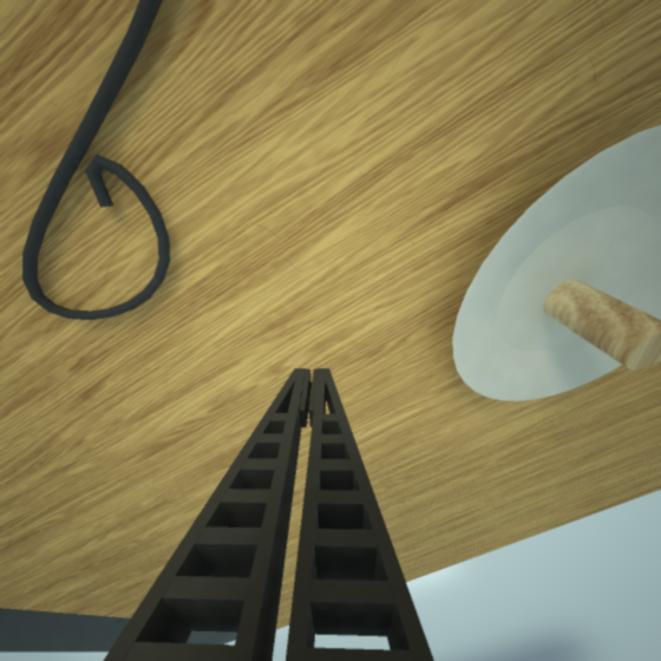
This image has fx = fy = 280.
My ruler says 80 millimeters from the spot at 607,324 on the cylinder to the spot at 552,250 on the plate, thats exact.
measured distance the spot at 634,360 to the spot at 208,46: 382 millimeters
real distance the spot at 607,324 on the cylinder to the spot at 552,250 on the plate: 80 millimeters
